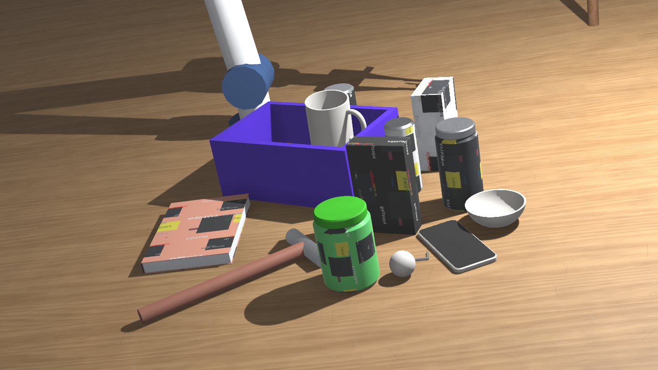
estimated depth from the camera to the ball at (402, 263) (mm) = 1298
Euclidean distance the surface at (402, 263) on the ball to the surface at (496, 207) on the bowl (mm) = 243
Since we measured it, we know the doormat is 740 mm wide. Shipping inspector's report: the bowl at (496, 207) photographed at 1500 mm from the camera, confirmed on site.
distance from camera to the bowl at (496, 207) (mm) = 1500
